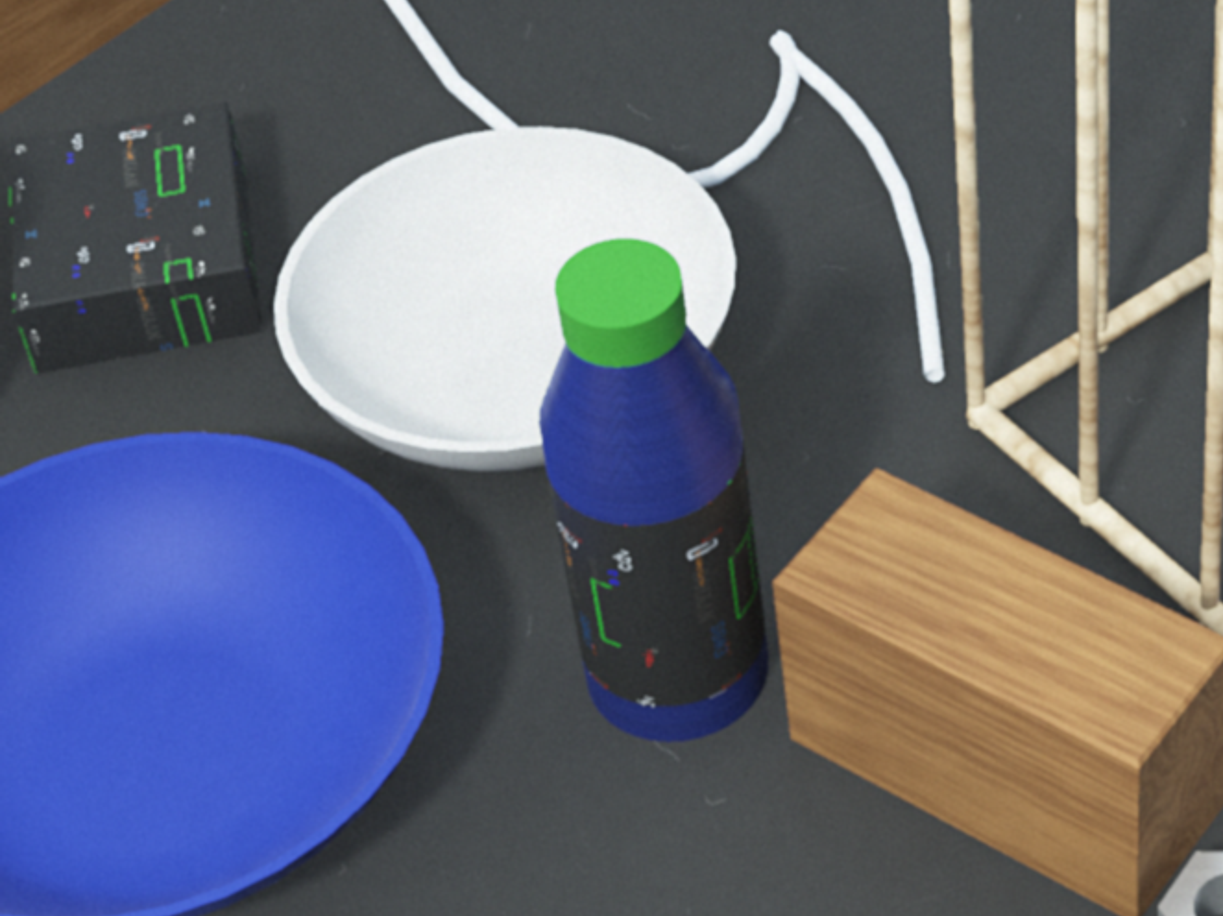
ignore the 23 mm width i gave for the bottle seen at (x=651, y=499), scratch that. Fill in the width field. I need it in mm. 47
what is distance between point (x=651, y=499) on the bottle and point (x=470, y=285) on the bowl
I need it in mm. 203
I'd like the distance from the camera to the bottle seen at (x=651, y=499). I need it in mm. 742
